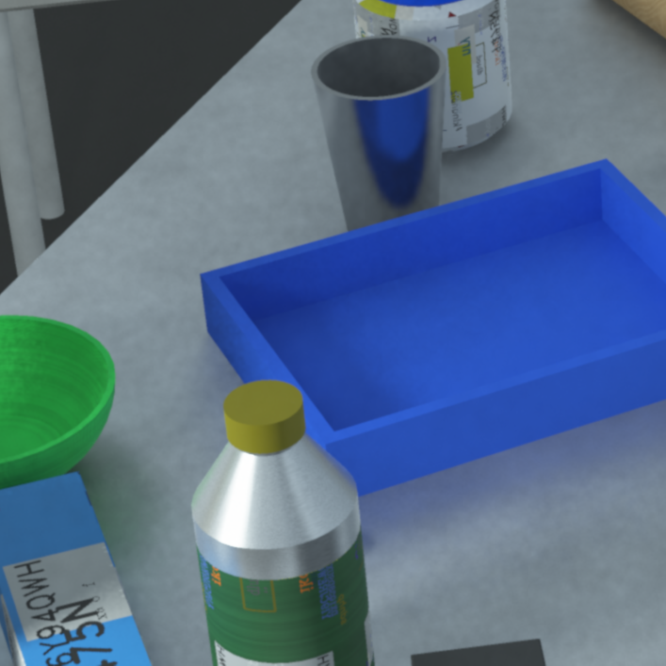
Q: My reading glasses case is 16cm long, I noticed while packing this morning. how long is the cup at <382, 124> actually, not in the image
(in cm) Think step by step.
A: Distance from the camera ≈ 149.6 cm
Edge pixels: (371, 35), (412, 213)
Size in the image = sqrt((412 - 371)^2 + (213 - 35)^2) = 183 px
Focal length ≈ 3010 px
True size = distance from the camera * size in the image / focal length = 149.6 * 183 / 3010 = 9.1 cm
